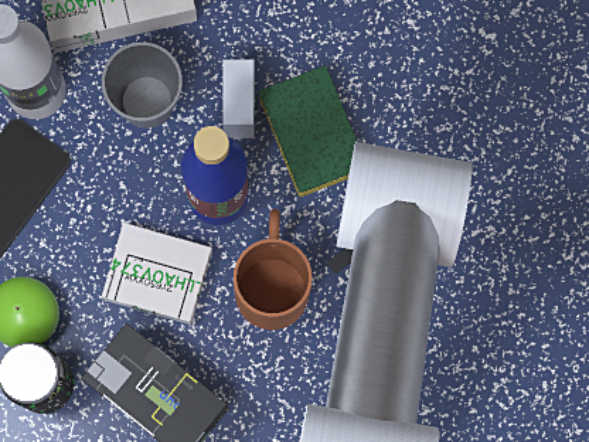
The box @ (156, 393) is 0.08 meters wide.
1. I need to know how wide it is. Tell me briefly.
0.08 meters
